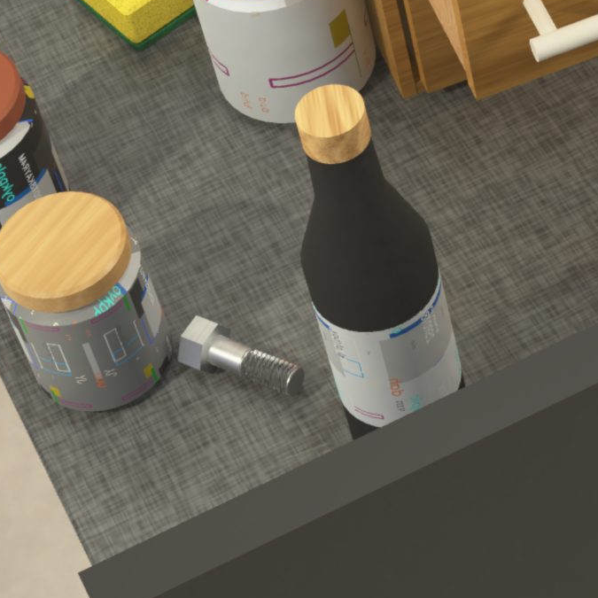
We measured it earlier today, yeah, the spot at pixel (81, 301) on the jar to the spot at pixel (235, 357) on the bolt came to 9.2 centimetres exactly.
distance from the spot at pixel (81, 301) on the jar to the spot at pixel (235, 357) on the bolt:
9.2 centimetres
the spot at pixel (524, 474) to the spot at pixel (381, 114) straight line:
63.9 centimetres
